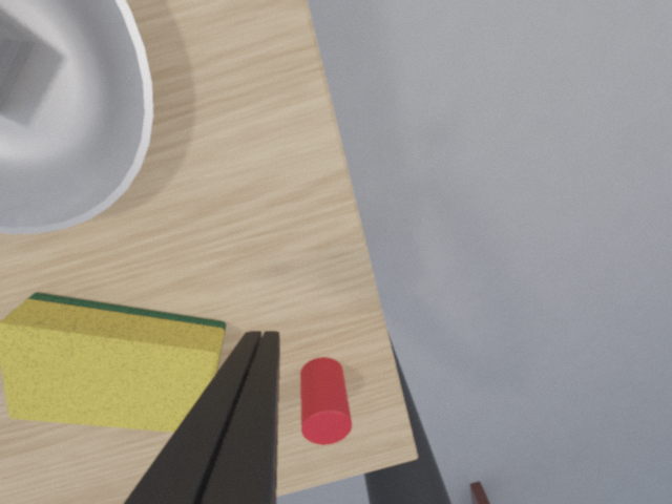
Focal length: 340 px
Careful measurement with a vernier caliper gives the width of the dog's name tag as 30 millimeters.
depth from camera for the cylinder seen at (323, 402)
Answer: 206 millimeters.
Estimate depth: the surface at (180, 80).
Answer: 155 millimeters.
